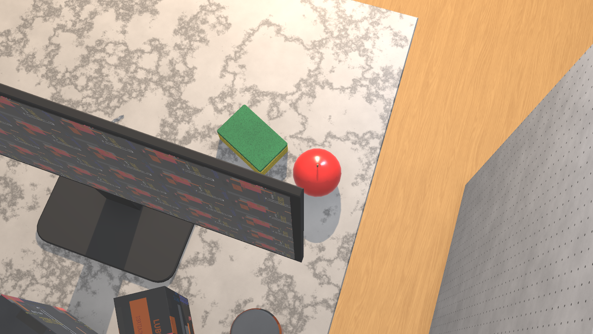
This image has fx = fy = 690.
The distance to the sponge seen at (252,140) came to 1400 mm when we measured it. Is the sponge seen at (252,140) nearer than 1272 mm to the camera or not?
no

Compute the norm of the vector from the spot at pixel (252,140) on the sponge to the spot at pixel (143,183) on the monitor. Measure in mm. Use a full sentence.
A straight line from the spot at pixel (252,140) on the sponge to the spot at pixel (143,183) on the monitor would be 442 mm long.

